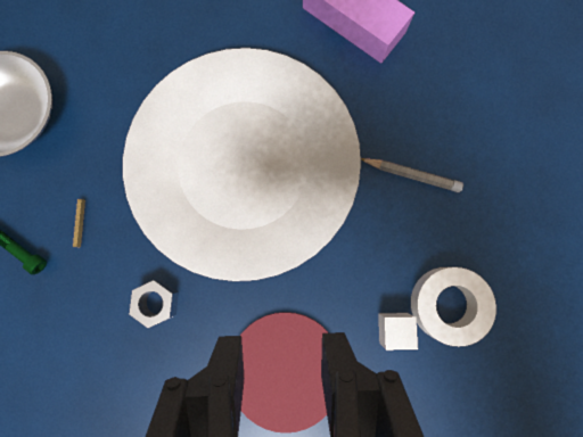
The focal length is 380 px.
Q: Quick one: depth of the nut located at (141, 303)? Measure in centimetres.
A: about 30.9cm
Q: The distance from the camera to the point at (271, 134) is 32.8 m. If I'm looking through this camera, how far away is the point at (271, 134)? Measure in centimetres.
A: It looks closer to 32.8cm, so I'd double-check that 32.8 m.
